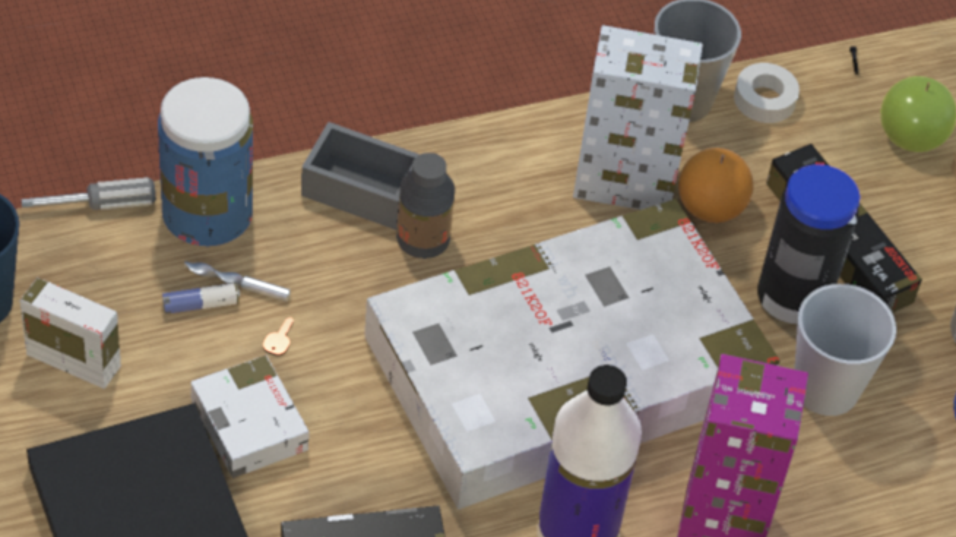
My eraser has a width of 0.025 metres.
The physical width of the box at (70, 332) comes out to 0.09 metres.
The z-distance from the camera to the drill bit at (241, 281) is 2.15 metres.
